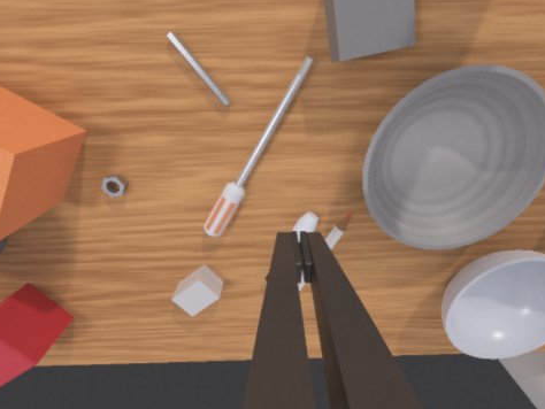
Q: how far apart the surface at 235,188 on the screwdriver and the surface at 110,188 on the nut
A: about 82 millimetres
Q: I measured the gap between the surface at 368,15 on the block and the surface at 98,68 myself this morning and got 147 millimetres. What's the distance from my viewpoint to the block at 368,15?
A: about 135 millimetres
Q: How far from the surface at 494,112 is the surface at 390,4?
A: about 90 millimetres
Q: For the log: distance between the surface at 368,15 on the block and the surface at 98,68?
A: 147 millimetres
